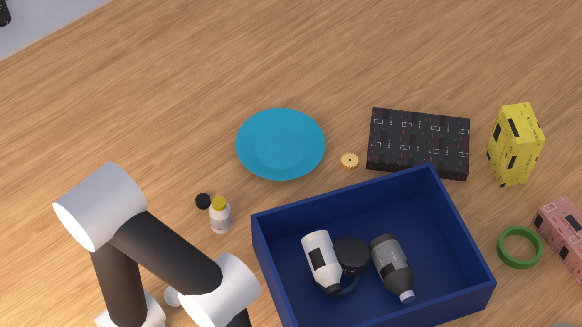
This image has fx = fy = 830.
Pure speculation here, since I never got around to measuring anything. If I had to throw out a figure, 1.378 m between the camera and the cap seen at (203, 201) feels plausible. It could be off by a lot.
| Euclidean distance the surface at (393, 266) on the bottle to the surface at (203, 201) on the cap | 0.438 m. |
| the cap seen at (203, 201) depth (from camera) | 1.816 m. |
